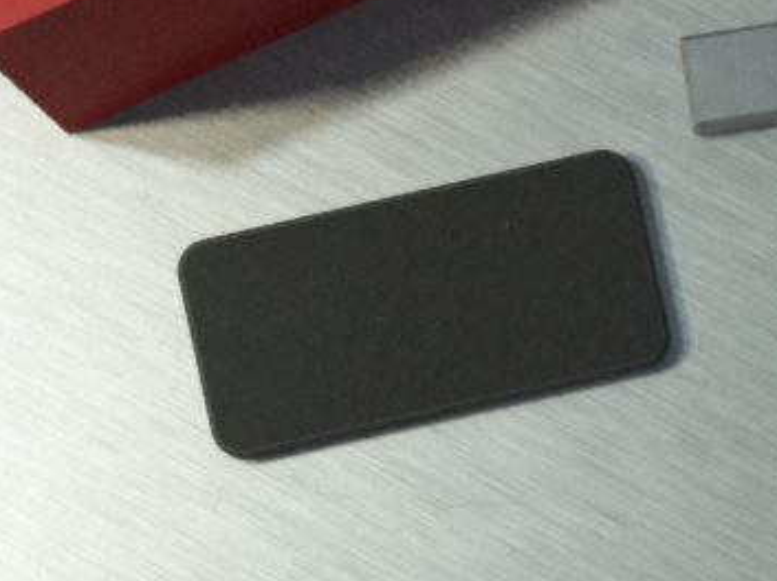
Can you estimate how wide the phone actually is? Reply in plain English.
It's about 2.8 inches across.
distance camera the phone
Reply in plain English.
About 46.1 inches.
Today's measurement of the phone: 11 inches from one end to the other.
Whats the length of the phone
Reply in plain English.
11 inches.
